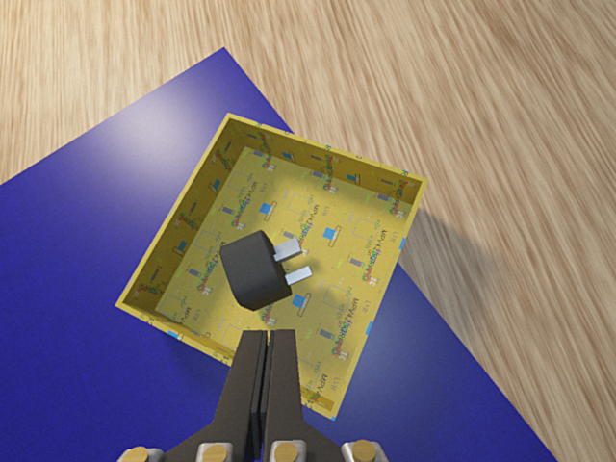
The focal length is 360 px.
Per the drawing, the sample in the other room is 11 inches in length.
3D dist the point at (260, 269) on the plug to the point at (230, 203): 3 inches
